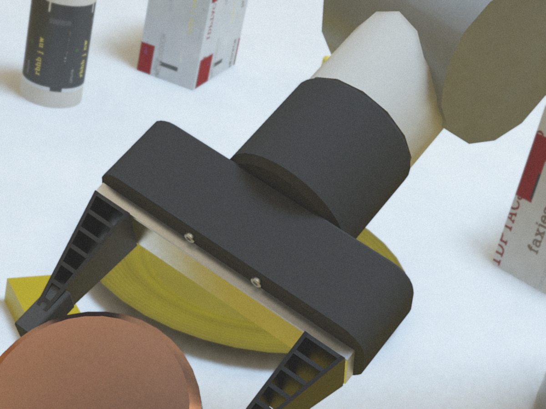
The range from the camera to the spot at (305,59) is 1249 mm.
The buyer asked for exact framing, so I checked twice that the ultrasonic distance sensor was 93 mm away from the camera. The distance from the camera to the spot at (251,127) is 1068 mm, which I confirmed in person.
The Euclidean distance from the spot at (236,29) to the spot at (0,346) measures 530 mm.
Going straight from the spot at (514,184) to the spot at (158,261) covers 388 mm.
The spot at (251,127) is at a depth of 1068 mm.
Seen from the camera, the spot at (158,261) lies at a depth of 827 mm.
